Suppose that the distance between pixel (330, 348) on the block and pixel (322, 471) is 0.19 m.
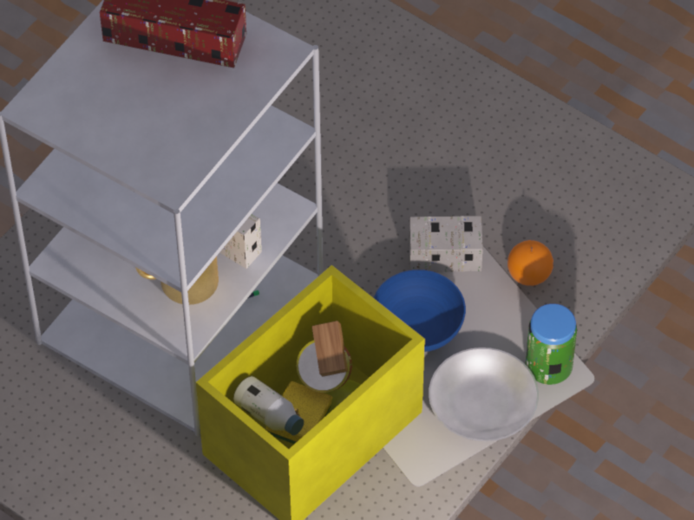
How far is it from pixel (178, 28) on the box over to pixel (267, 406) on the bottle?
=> 0.62 m
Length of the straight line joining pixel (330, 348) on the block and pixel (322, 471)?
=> 0.19 m
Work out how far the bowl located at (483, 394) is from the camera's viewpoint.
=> 4.52 m
